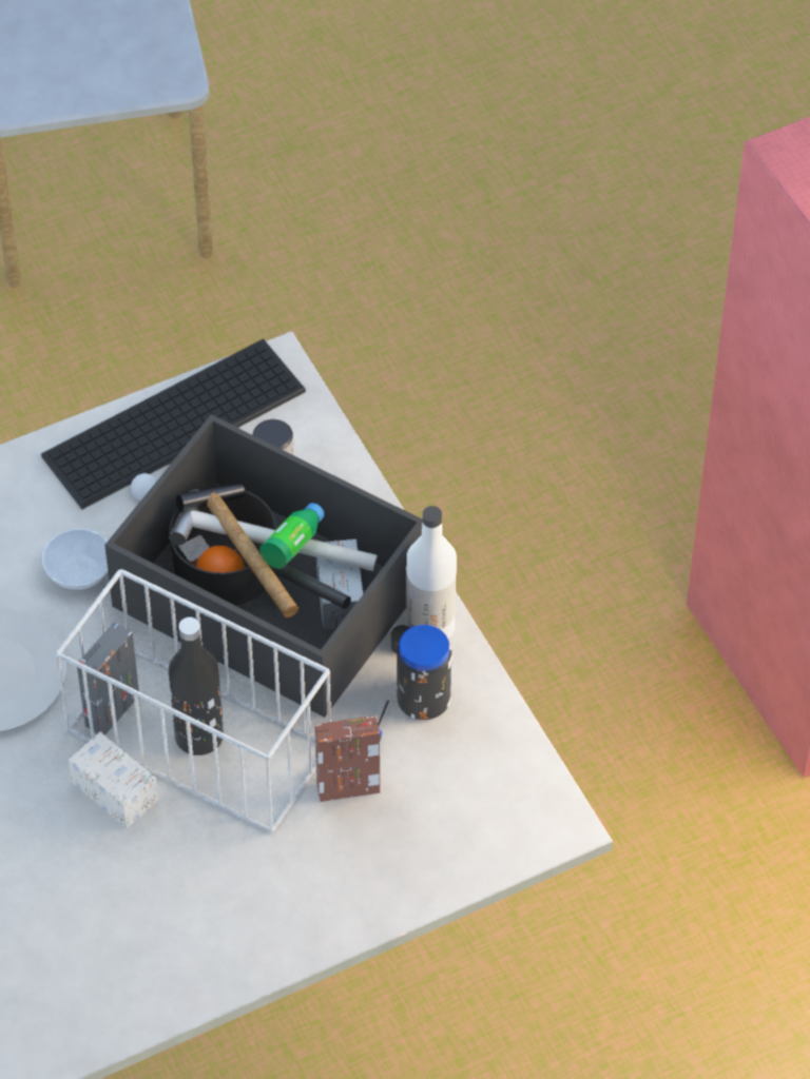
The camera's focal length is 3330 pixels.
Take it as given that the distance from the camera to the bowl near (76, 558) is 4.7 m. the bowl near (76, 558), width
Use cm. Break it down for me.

Distance = 470.0 cm, as given
Edge pixels: (42, 558), (105, 558)
Size in the image = 105 − 42 = 63 px
Actual size = distance × size in the image / focal length = 470.0 × 63 / 3330 = 8.9 cm
